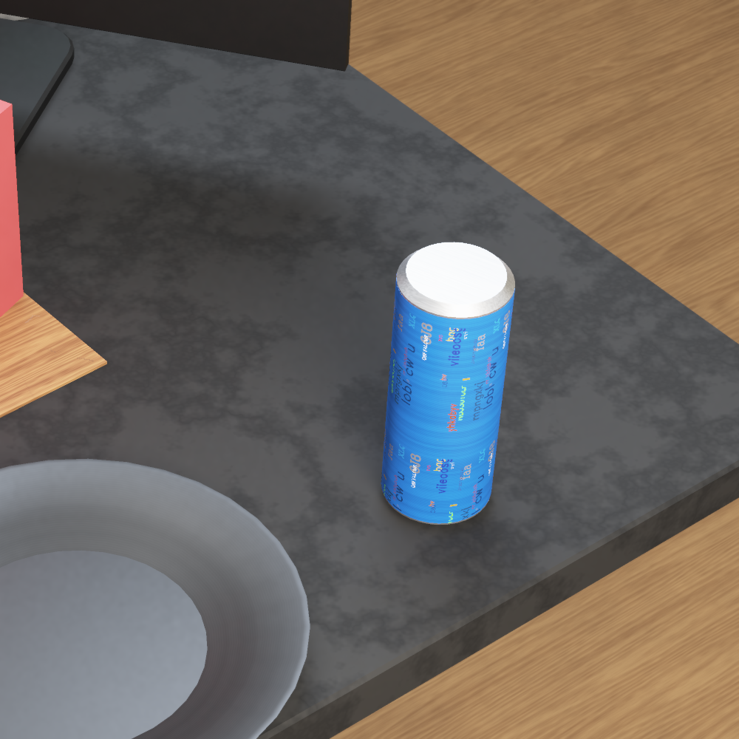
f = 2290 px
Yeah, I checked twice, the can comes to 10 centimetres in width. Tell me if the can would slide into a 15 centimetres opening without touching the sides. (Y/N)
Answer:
Y.
